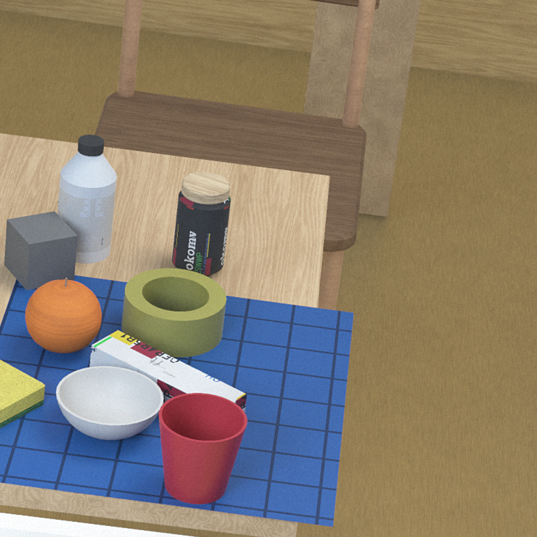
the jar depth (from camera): 2.78 m
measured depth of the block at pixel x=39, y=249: 2.72 m
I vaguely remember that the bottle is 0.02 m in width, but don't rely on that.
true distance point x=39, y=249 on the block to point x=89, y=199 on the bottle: 0.09 m
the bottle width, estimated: 0.06 m
